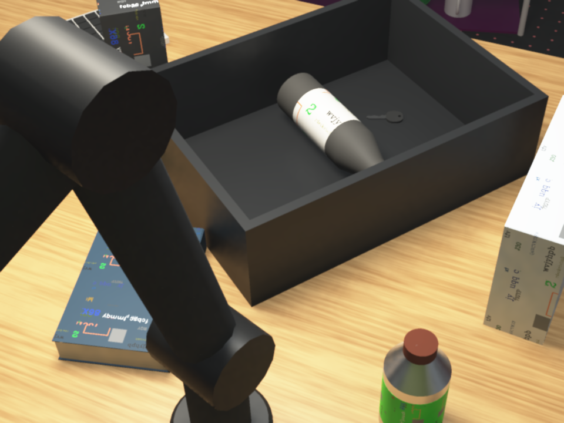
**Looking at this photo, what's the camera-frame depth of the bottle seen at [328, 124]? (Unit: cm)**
108.4

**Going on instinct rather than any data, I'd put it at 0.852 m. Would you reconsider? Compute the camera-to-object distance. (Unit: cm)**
108.4

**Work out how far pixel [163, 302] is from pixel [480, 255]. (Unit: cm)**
49.3

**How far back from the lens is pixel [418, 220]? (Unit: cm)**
102.9

